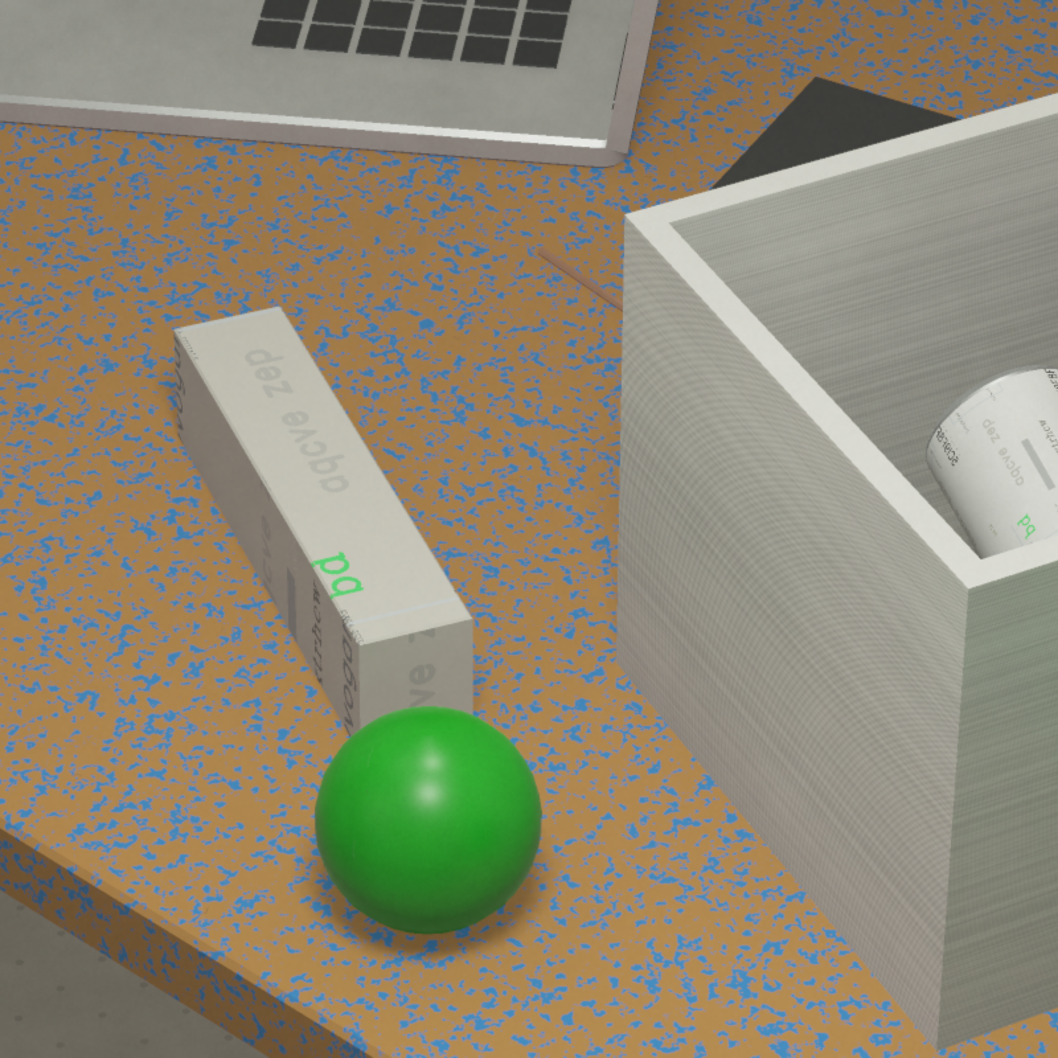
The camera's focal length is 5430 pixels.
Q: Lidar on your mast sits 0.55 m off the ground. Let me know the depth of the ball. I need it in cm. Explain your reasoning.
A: True span: about 6.6 cm
Opposite edges: (347, 900), (508, 739)
Span in the image = sqrt((508 - 347)^2 + (900 - 739)^2) = 228 px
Distance = focal length * true span / span in the image = 5430 * 6.6 / 228 = 157.2 cm
